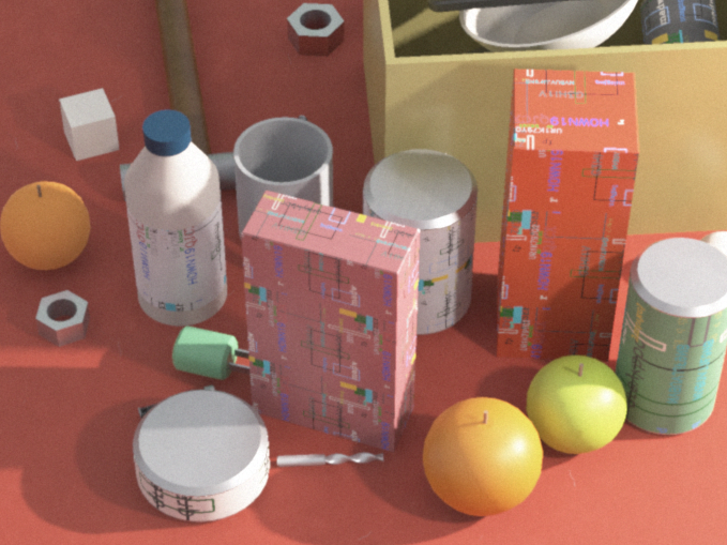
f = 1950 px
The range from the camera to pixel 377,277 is 45 inches.
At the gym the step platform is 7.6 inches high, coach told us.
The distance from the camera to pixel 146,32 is 60.7 inches.
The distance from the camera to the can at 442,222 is 49.2 inches.
